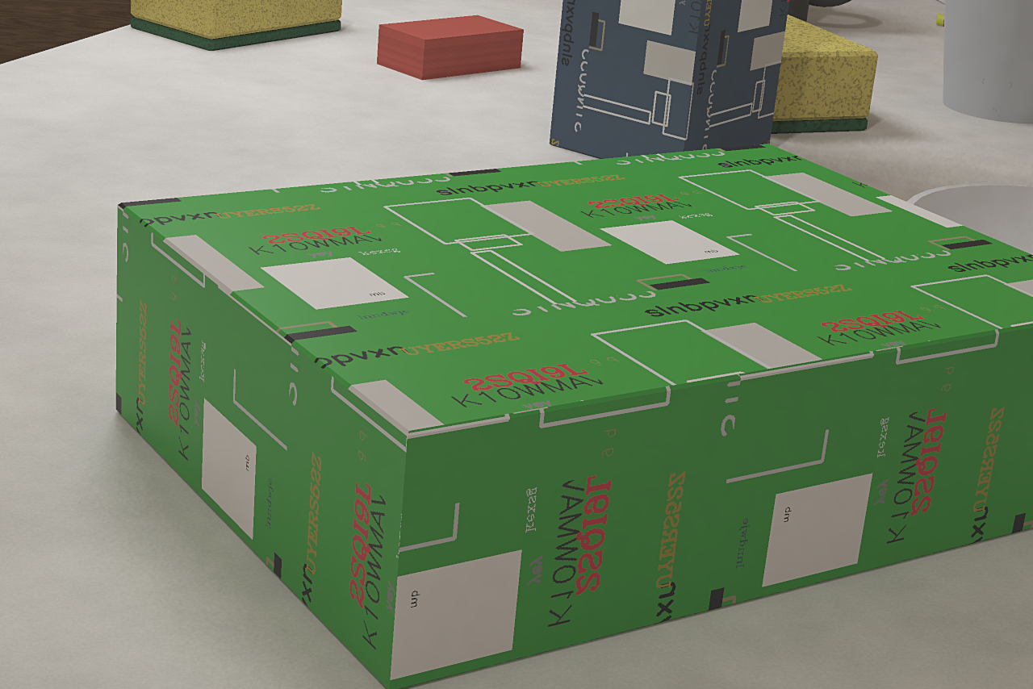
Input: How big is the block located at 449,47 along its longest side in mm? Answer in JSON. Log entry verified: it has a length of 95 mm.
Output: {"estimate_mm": 95}
